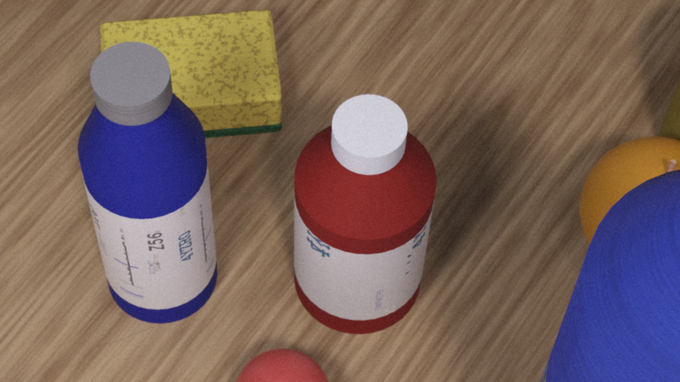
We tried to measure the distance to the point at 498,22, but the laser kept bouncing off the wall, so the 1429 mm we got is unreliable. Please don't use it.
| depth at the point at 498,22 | 771 mm |
